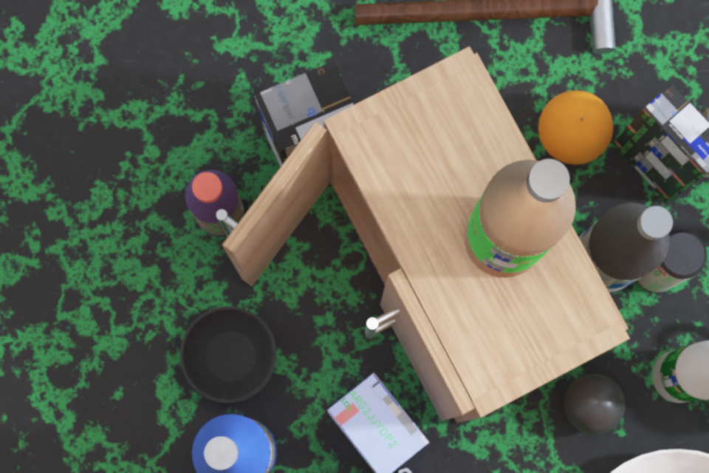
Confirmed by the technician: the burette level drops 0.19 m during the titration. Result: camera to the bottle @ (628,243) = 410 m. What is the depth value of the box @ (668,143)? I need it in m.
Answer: about 1.5 m
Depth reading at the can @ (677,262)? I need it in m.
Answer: about 1.51 m
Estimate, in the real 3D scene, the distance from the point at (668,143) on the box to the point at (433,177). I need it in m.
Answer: about 0.29 m
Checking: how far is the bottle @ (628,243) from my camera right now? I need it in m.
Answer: That 410 m doesn't fit this picture. I'd estimate 1.41 m.
